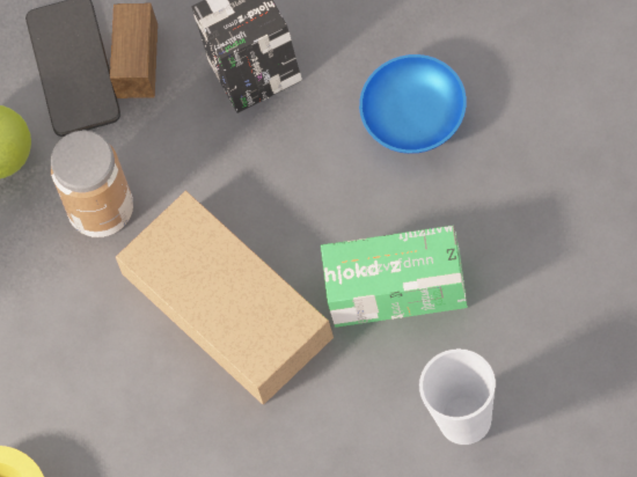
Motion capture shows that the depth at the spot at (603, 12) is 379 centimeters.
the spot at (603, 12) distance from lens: 379 centimeters
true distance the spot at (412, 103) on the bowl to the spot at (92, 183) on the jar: 28 centimeters
